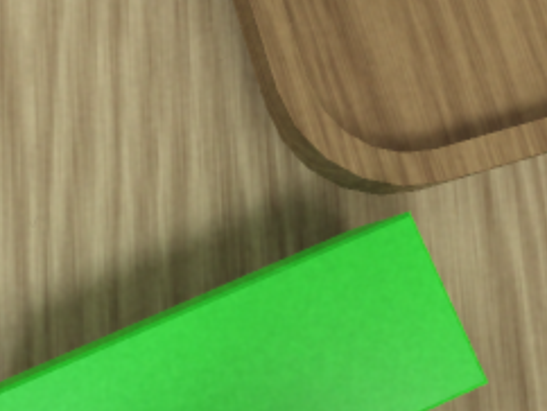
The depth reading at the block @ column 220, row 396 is 15.7 centimeters.
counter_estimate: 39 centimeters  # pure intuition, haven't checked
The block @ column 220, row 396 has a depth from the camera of 15.7 centimeters.
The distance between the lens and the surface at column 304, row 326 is 16.1 centimeters.
